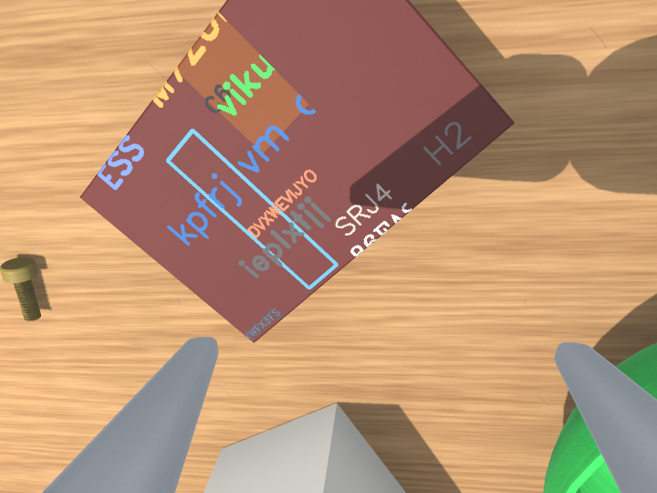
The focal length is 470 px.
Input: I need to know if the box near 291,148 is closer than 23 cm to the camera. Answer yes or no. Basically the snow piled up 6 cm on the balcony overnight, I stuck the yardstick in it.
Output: yes
